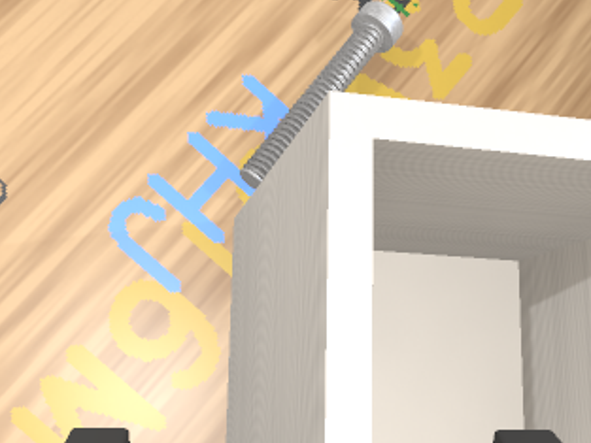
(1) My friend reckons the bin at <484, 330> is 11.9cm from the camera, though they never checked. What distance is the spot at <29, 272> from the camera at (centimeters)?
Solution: 11.5cm
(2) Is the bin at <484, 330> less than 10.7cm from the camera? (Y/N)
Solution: N
